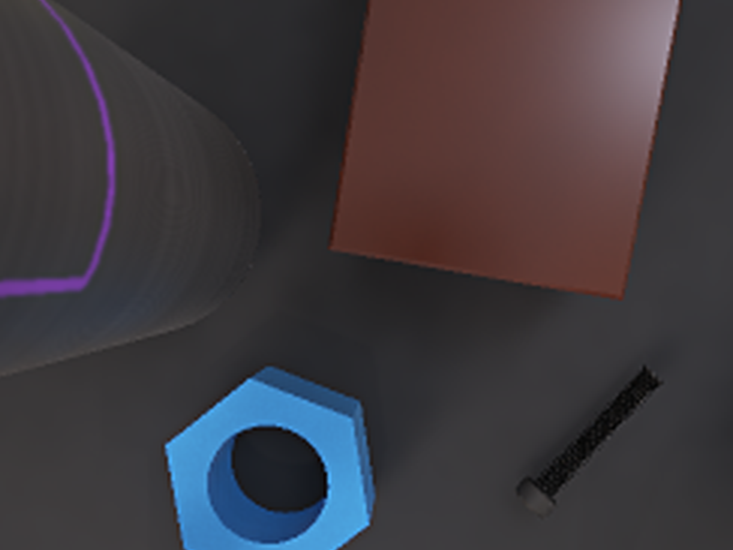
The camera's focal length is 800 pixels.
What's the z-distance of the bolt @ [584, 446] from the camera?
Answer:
It's 171 mm away.
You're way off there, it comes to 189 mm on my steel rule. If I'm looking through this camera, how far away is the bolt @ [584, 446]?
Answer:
The camera is 189 mm from the bolt @ [584, 446].
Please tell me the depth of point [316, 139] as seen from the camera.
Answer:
The camera is 201 mm from point [316, 139].
